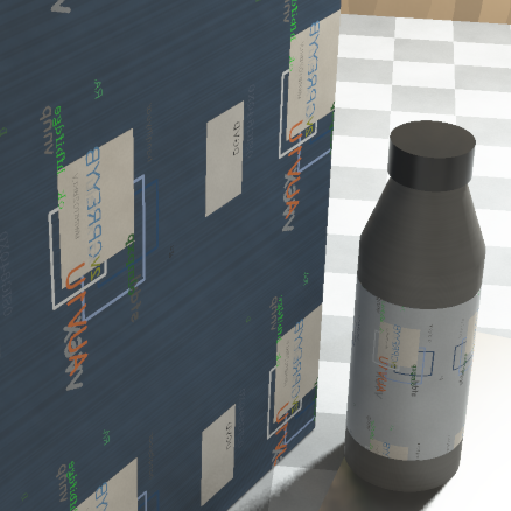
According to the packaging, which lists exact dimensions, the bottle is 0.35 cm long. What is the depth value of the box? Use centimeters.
41.5 cm.
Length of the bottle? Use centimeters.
About 14.3 cm, going by the photo. Is 0.35 cm a typo?
